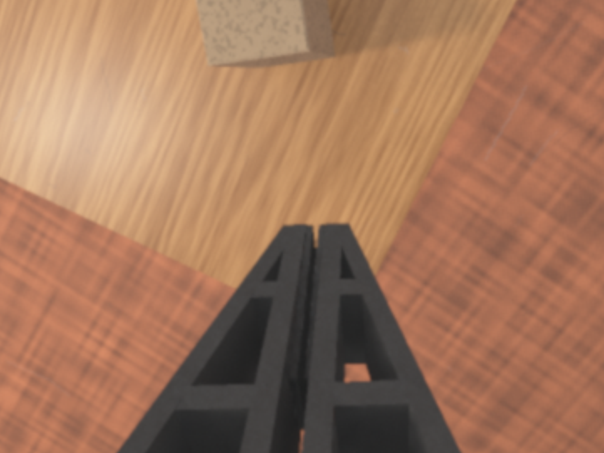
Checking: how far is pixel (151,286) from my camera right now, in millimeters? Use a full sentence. In camera coordinates, pixel (151,286) has a depth of 270 mm.
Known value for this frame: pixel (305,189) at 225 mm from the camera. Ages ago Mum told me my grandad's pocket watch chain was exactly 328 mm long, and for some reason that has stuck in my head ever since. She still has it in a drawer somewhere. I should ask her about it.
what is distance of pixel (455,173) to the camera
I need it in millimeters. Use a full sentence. In camera coordinates, pixel (455,173) has a depth of 211 mm.
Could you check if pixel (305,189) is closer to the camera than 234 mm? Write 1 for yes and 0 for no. 1
